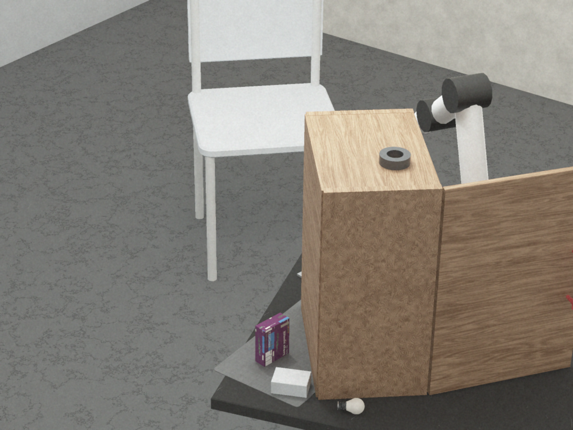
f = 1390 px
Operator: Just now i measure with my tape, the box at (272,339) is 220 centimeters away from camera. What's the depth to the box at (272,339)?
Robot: 220 centimeters
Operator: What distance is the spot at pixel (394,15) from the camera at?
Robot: 443 centimeters
